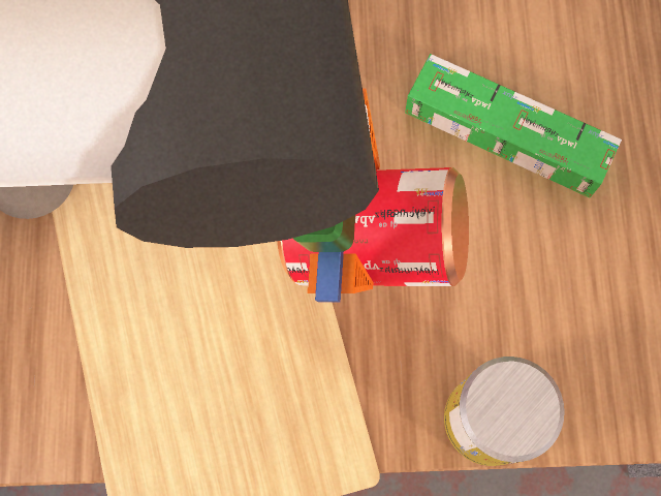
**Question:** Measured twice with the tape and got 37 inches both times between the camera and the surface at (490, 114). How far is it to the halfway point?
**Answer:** 18.5 inches

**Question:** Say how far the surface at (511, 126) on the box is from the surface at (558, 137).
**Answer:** 2 inches

